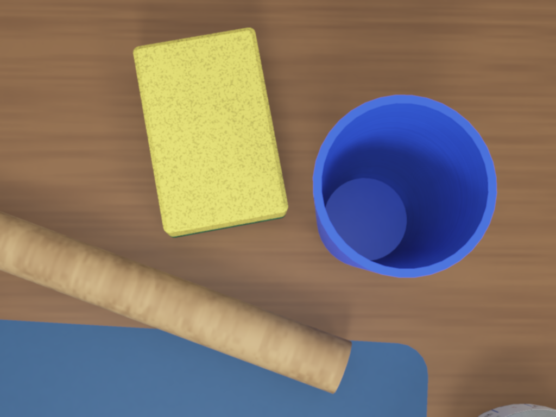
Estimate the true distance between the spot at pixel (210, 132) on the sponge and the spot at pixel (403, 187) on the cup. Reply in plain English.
A straight line from the spot at pixel (210, 132) on the sponge to the spot at pixel (403, 187) on the cup would be 92 millimeters long.
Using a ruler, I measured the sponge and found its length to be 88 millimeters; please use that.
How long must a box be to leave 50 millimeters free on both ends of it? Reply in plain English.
Going by the figure you gave, it's 188 millimeters.
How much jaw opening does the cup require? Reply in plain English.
Edge to edge, the cup spans 64 millimeters.
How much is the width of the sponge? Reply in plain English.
Measured across, the sponge comes to 56 millimeters.
